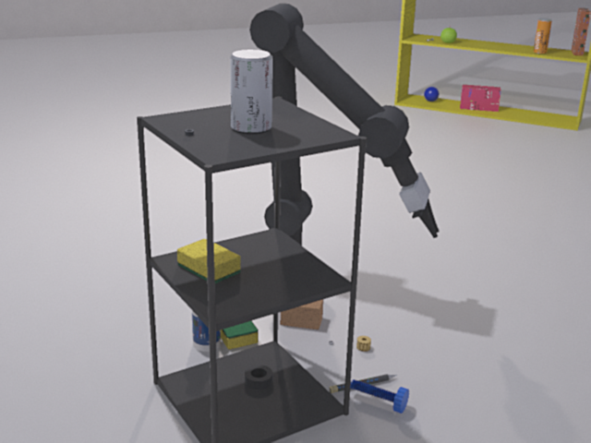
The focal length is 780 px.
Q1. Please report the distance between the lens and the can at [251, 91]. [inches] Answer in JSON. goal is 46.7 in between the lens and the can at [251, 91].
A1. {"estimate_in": 47.6}

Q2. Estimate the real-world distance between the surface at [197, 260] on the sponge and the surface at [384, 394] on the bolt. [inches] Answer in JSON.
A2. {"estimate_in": 17.6}

